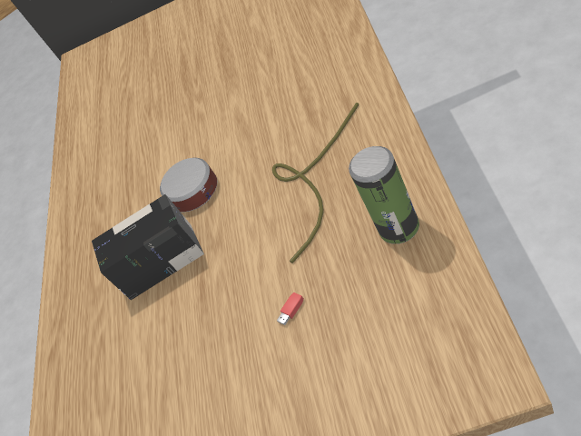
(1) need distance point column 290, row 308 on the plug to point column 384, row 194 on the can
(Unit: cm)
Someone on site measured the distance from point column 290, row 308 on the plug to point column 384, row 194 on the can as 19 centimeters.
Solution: According to the information above, 19 centimeters.
